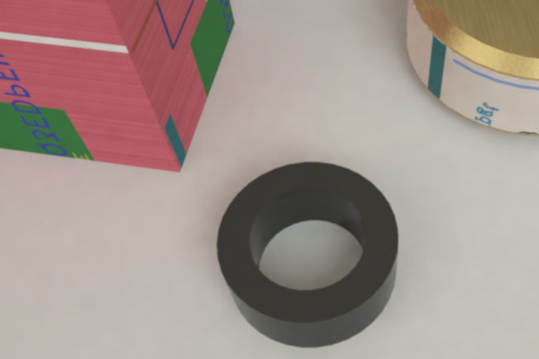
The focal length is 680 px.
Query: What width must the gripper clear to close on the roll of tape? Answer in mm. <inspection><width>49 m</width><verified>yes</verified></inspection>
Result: Roughly 49 millimeters. The 49 m figure must have the wrong number or unit.
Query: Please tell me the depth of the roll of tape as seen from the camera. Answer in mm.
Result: around 203 millimeters
